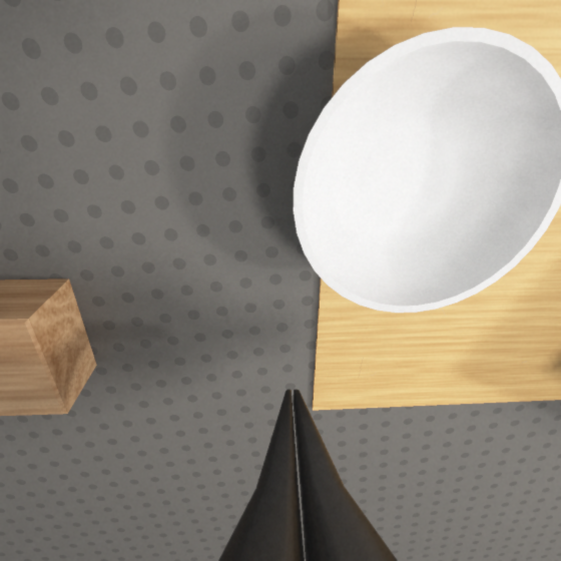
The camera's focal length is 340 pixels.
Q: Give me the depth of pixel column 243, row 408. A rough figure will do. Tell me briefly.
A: 20 cm or so.
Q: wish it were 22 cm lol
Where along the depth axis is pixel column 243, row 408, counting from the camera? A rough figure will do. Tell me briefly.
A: I'd say 20 cm.
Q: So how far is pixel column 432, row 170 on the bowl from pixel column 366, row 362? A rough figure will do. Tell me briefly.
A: It's about 10 cm.
